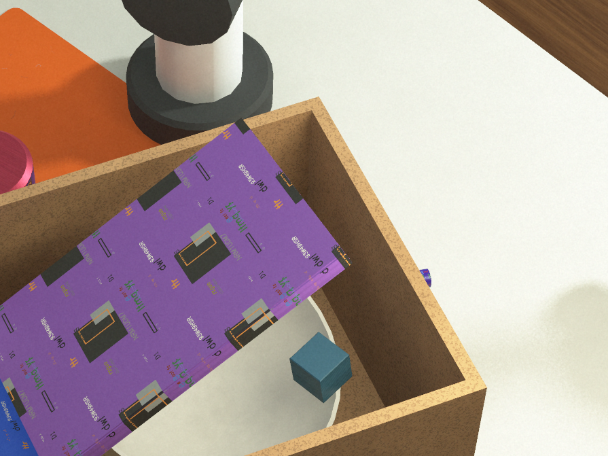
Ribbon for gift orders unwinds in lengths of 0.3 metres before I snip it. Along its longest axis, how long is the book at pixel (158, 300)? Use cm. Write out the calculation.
Depth ≈ 121.6 cm
Edge pixels: (14, 406), (297, 190)
Size in pixels = √((297 - 14)² + (406 - 190)²) = 356 px
Focal length ≈ 1940 px
Physical size = depth · size in pixels / focal length = 121.6 · 356 / 1940 = 22.3 cm
